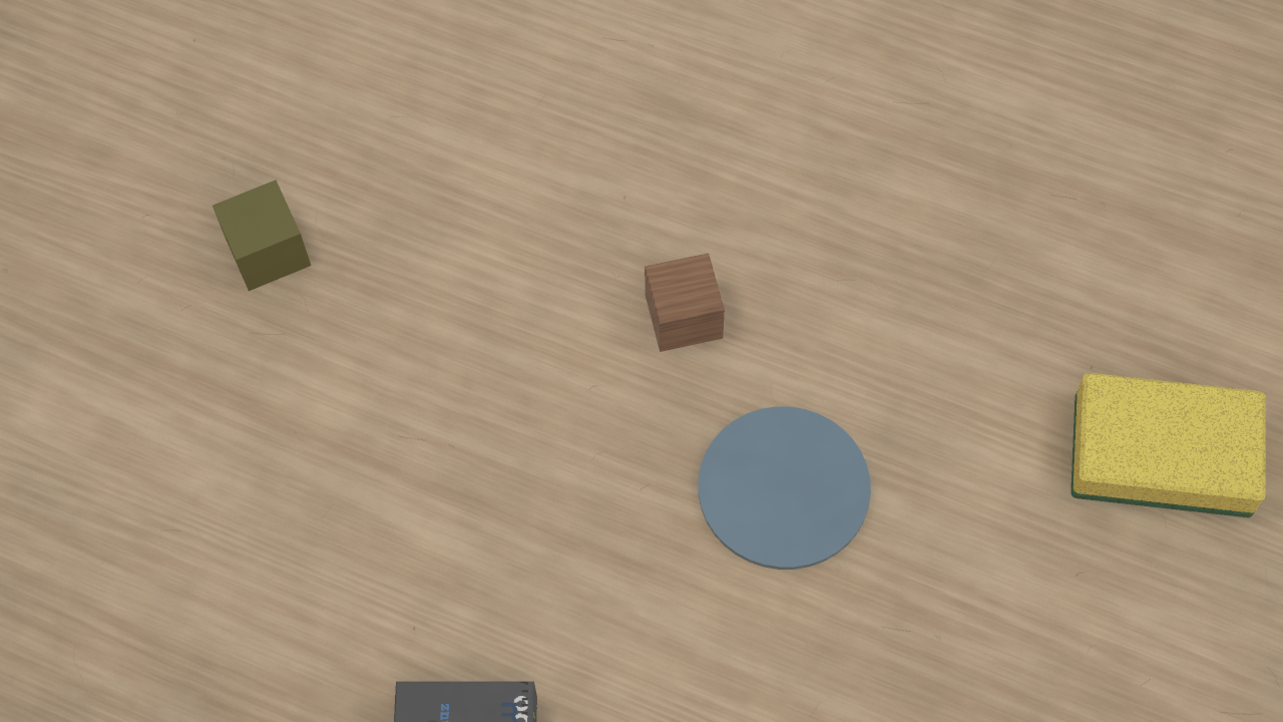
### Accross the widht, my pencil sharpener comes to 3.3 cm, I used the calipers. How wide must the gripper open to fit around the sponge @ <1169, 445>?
Roughly 6.4 cm

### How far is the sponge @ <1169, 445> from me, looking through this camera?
Roughly 105.2 cm

